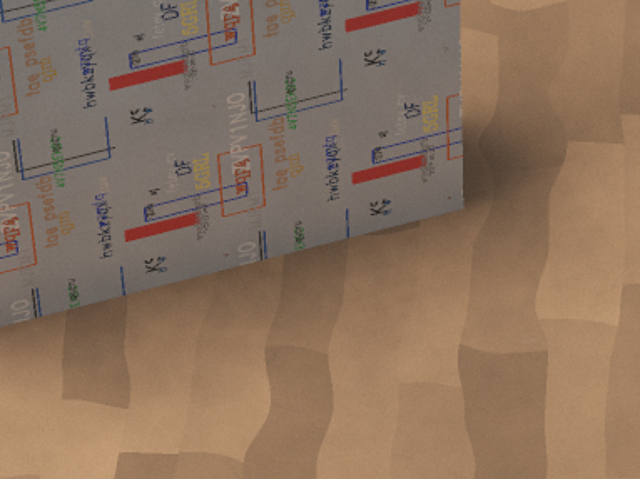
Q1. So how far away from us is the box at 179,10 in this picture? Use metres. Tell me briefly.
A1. About 2.04 m from the camera.

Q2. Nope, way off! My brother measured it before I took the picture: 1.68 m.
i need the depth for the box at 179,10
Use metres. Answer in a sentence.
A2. It's 1.68 m away.

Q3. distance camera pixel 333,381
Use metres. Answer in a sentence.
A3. The depth is 1.76 m.

